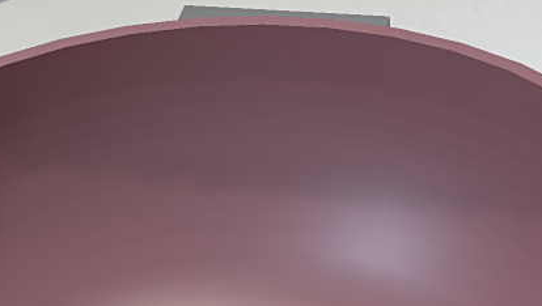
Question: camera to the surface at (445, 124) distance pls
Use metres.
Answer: 0.345 meters

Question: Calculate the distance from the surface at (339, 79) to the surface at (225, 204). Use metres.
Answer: 0.028 meters

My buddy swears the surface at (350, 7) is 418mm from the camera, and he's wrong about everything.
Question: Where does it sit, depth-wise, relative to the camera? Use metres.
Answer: 0.444 meters

